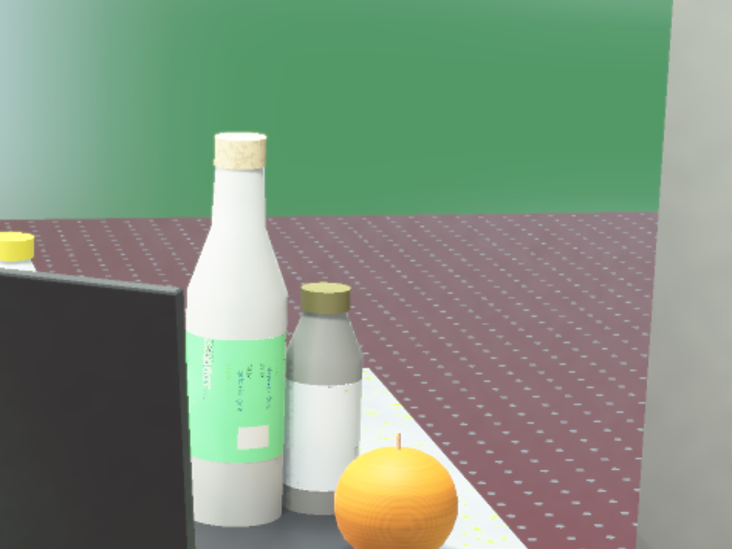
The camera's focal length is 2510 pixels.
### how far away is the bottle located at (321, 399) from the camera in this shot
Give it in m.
1.51 metres

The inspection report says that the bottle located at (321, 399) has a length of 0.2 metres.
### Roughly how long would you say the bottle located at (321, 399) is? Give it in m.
0.2 metres

